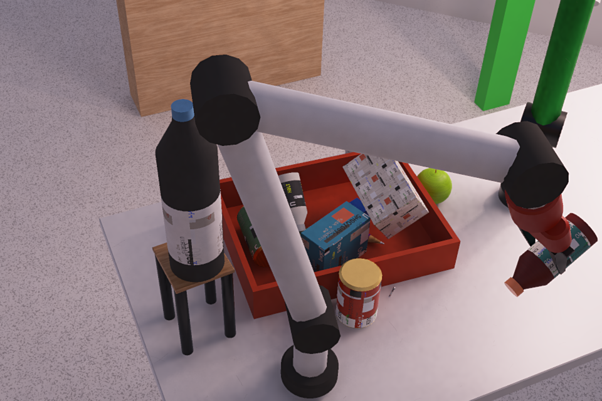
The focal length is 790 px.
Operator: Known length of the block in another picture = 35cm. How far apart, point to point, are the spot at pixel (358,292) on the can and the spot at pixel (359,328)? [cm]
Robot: 10
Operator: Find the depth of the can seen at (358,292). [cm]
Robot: 133
